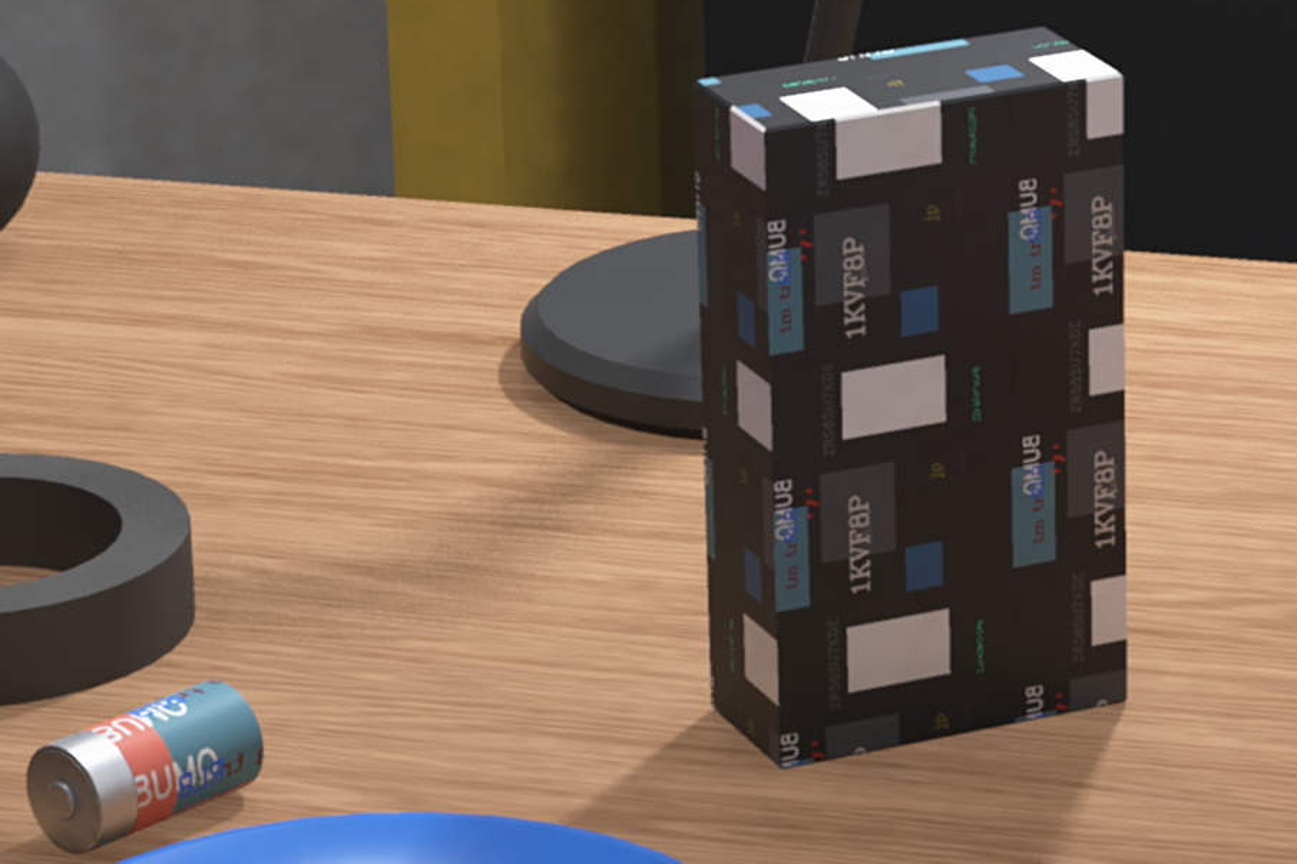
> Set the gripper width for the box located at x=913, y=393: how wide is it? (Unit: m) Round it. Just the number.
0.1
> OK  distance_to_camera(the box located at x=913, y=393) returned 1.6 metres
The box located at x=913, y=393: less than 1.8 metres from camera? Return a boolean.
true
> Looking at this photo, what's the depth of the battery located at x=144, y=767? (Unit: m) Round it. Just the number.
1.6
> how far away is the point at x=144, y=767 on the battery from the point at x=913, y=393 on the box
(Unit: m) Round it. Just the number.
0.2
